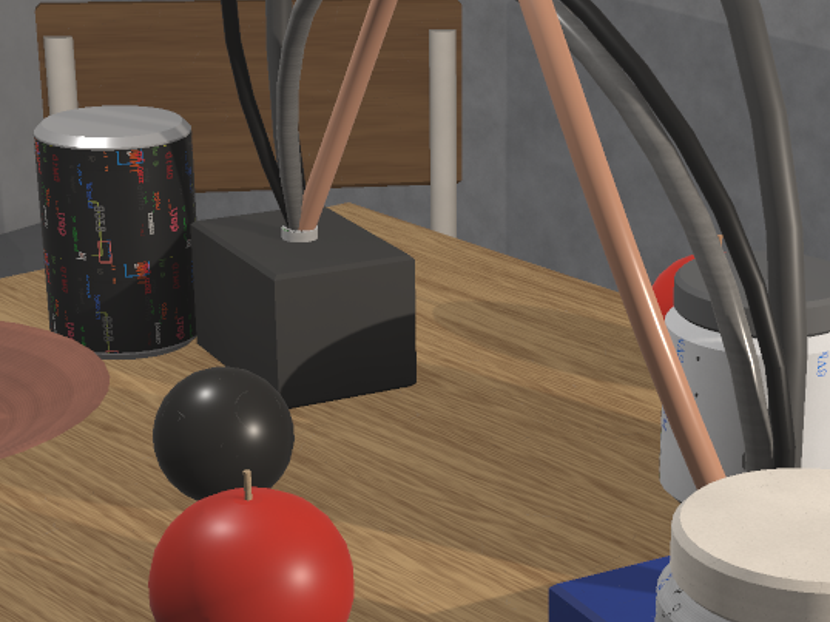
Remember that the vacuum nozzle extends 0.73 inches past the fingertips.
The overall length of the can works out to 4.9 inches.
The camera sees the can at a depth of 38.3 inches.
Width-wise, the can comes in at 2.7 inches.
